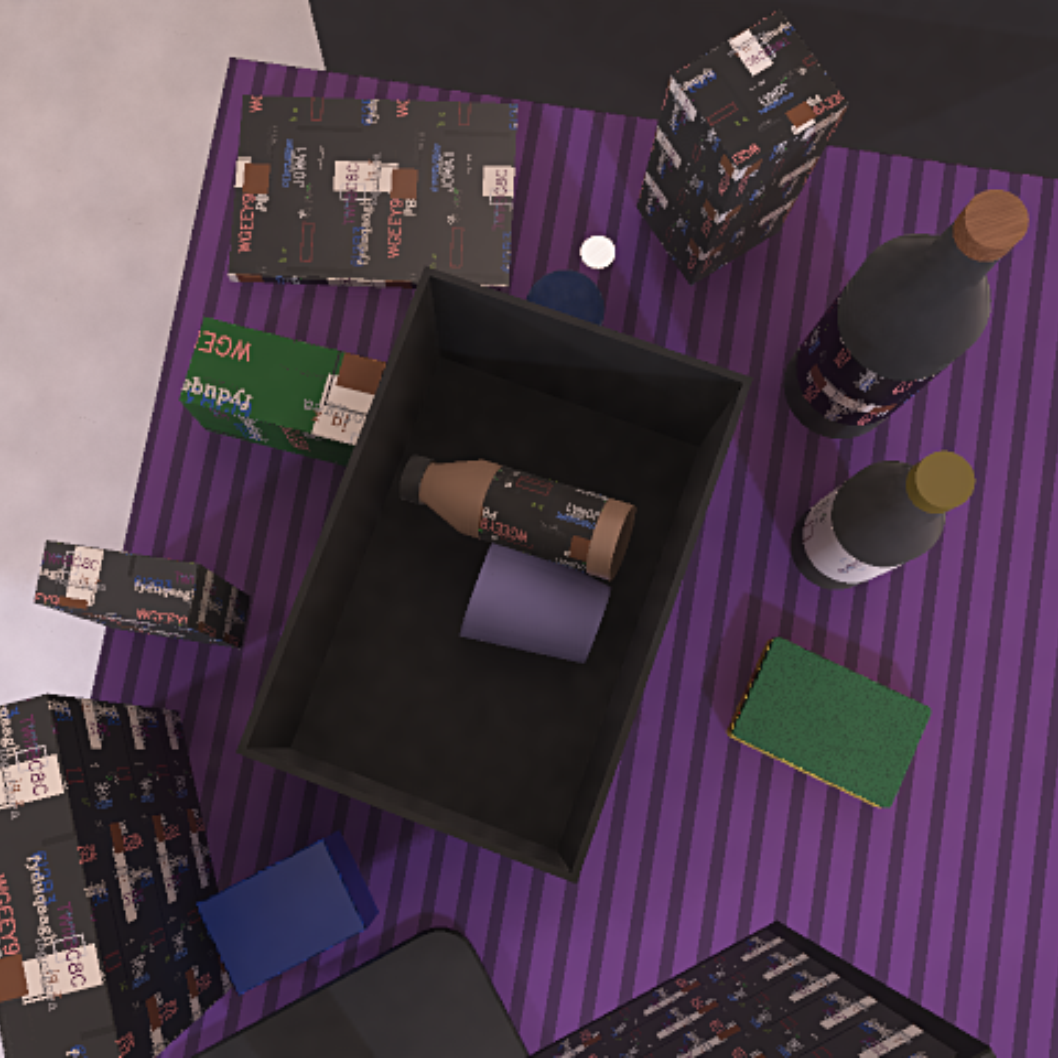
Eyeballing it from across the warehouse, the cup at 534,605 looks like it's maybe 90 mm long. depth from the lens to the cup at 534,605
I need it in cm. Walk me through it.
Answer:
Real size ~ 8.1 cm
Opposite edges: (474, 588), (595, 628)
Size in the image = sqrt((595 - 474)**2 + (628 - 588)**2) = 127 px
Focal length ~ 1370 px
Depth = focal length * real size / size in the image = 1370 * 8.1 / 127 = 87.4 cm
